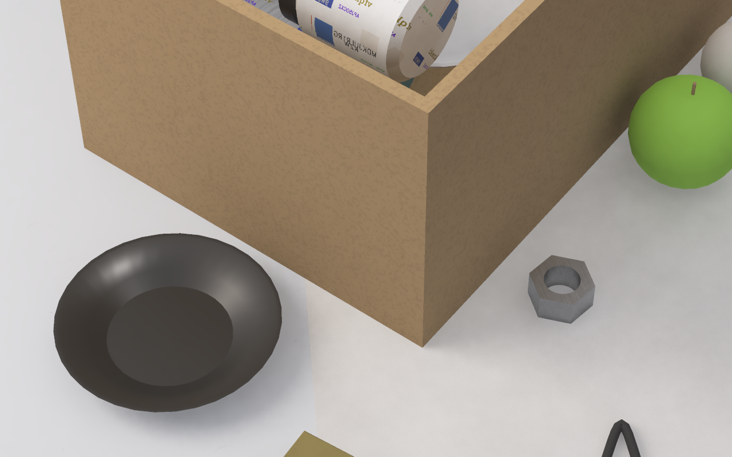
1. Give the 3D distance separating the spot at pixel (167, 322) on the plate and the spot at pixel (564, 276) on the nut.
0.266 m.
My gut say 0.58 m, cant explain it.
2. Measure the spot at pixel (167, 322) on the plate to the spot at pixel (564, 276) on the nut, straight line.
0.266 m.
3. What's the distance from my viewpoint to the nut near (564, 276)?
1.331 m.
